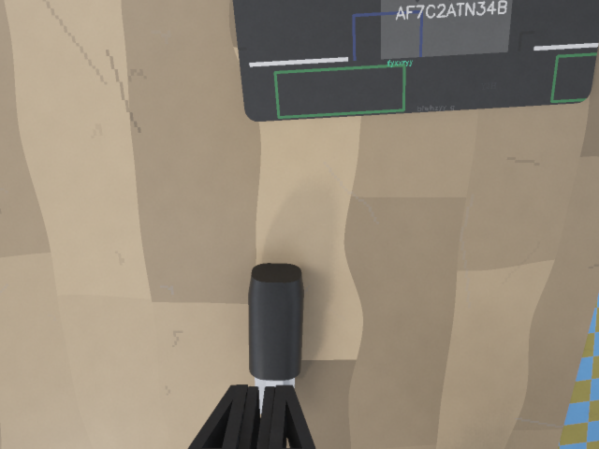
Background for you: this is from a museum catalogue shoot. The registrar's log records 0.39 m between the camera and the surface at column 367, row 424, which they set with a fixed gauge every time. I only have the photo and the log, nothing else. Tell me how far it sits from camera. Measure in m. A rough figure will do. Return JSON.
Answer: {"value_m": 0.39}
